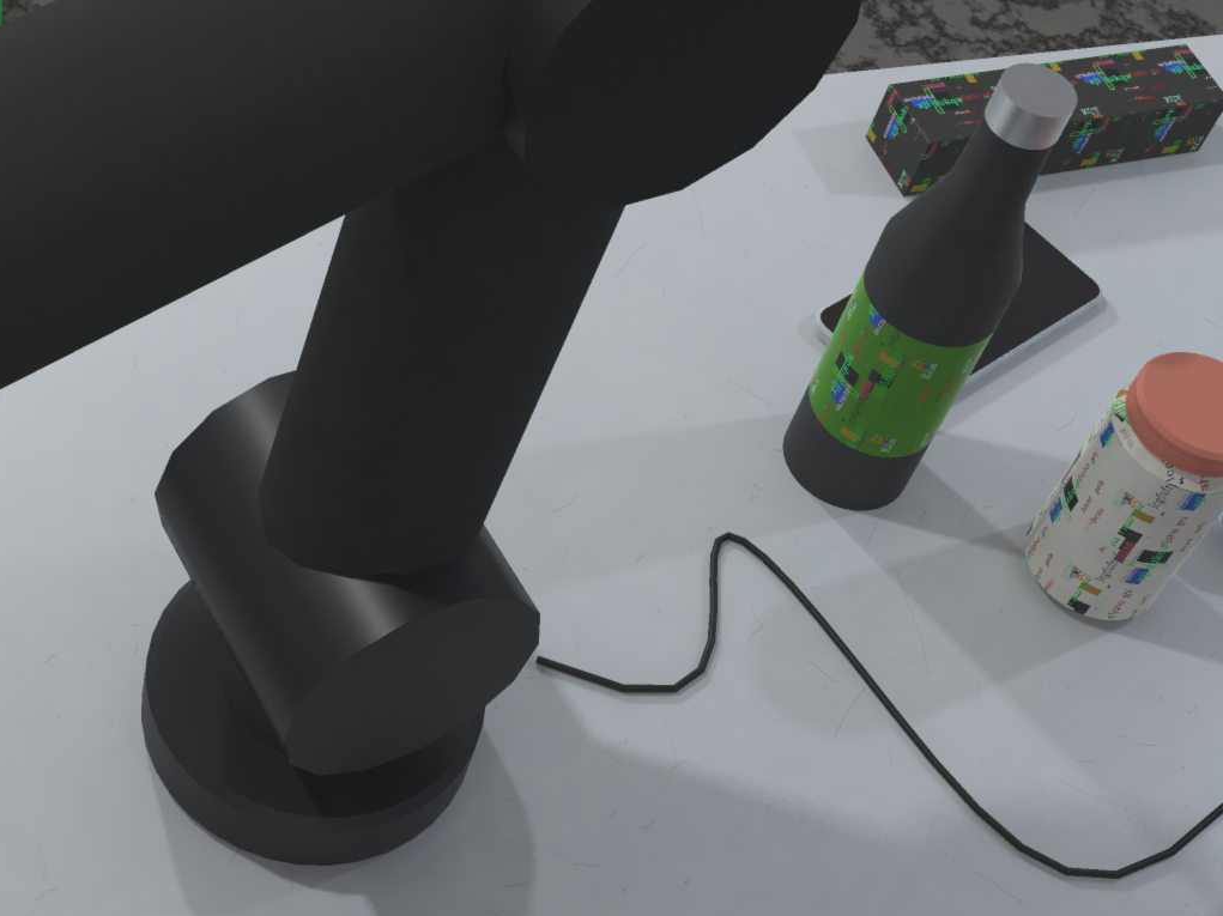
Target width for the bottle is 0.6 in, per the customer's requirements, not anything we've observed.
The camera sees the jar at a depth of 35.7 in.
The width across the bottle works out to 2.3 in.
